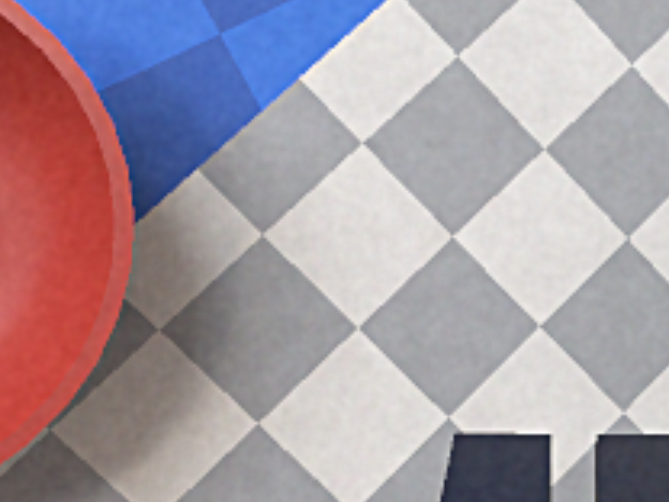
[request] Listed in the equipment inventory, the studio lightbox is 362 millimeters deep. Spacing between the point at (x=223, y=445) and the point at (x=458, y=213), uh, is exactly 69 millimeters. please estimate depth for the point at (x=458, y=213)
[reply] about 211 millimeters
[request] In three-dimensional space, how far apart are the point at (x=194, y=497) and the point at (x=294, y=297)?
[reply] about 46 millimeters
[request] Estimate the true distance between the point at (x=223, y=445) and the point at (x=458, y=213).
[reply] 69 millimeters
